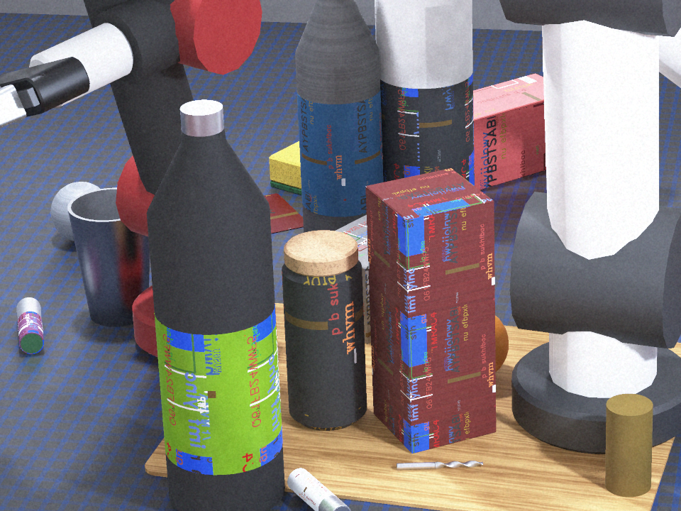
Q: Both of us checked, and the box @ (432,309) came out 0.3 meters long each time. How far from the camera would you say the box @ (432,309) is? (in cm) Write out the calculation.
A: True size = 30.0 cm (as stated)
Opposite edges: (428, 173), (438, 446)
Size in the image = sqrt((438 - 428)**2 + (446 - 173)**2) = 273 px
Focal length ~ 2310 px
Distance = focal length * true size / size in the image = 2310 * 30.0 / 273 = 253.8 cm
